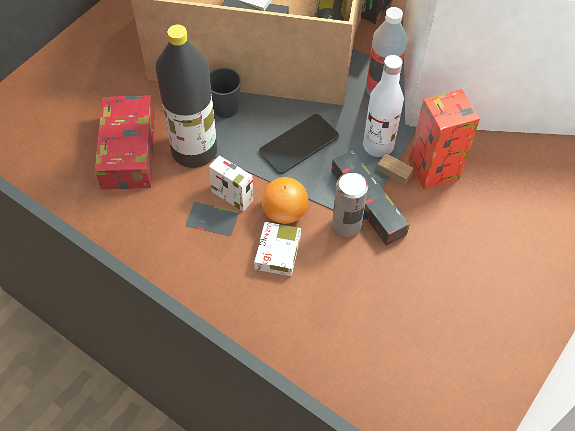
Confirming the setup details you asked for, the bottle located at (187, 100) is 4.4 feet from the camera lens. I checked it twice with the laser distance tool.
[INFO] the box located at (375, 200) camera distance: 4.7 feet
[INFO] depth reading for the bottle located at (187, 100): 4.4 feet
